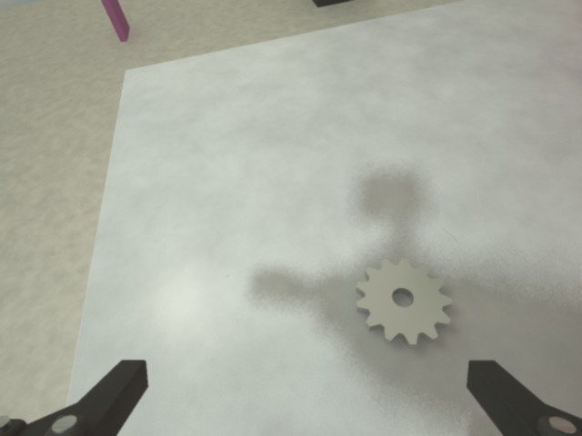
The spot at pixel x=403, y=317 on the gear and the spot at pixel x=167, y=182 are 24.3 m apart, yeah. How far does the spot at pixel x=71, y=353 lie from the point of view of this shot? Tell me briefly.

110.7 cm or so.

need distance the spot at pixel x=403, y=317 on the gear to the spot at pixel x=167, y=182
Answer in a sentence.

That 24.3 m doesn't fit this picture. I'd estimate 24.3 cm.

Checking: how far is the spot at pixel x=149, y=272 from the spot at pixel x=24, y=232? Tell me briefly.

Around 159.7 cm.

